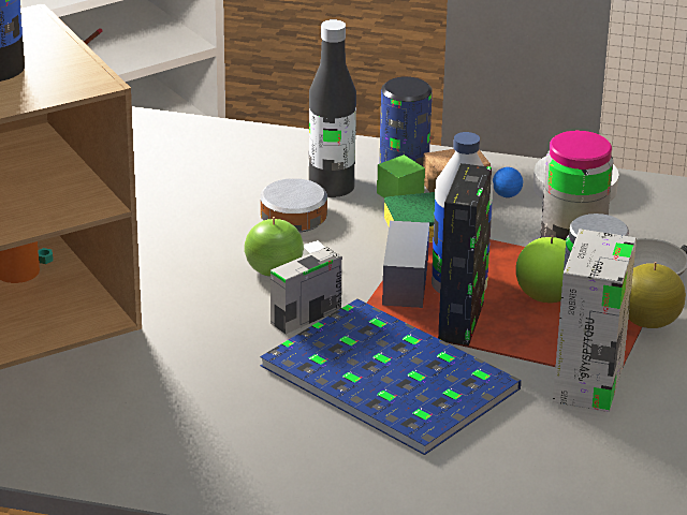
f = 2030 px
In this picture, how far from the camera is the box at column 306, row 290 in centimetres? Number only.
235
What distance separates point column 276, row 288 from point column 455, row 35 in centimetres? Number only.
187
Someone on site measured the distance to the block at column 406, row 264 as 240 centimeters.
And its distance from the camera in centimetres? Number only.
240
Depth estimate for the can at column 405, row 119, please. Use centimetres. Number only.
264
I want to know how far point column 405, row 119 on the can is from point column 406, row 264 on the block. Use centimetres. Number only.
31
